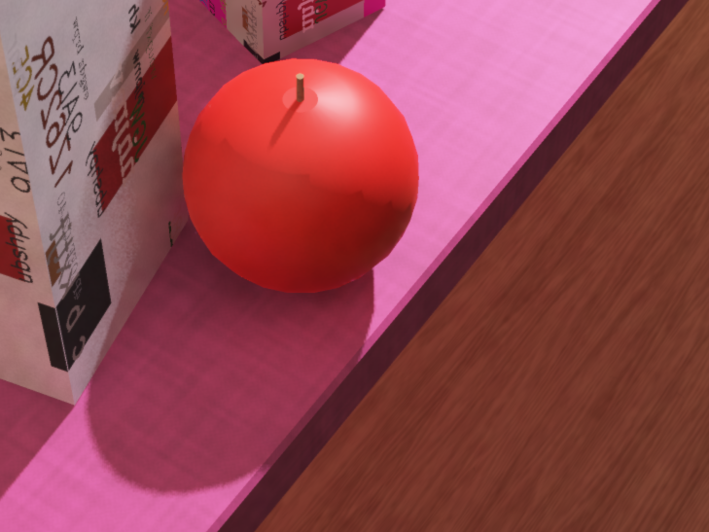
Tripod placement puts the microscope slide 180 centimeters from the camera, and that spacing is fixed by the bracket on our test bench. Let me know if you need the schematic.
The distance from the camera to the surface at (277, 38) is 63.5 centimeters.
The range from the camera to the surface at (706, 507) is 144.9 centimeters.
